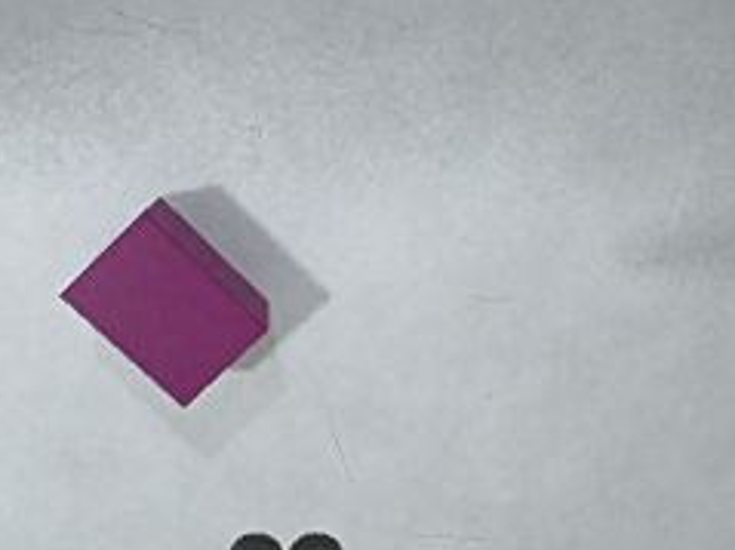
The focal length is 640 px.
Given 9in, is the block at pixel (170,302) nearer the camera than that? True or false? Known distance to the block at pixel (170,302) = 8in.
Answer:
true
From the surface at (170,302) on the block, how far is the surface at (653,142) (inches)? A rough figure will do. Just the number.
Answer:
7
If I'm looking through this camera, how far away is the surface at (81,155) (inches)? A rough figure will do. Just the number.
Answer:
9
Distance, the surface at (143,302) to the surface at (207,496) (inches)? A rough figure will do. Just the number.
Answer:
4
